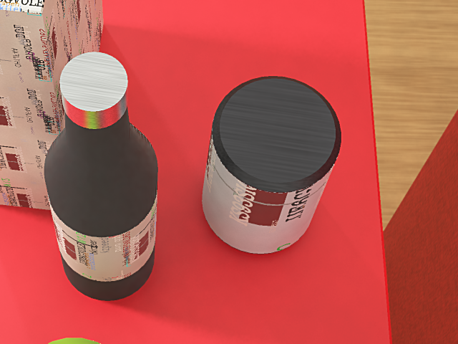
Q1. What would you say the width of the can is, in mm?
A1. I'd say 72 mm.

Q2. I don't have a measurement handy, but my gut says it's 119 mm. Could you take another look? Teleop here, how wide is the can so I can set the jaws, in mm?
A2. Somewhere near 72 mm.

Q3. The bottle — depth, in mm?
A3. That's 503 mm.

